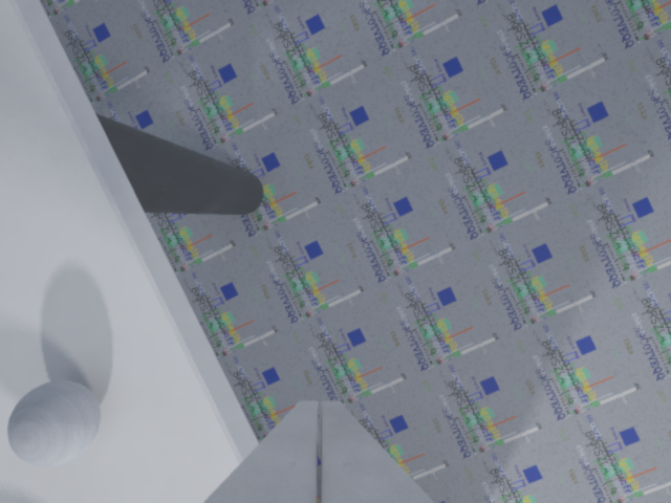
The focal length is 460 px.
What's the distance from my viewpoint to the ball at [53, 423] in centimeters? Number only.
20.5
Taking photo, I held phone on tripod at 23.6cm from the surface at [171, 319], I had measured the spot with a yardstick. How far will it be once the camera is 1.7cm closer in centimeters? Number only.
21.9
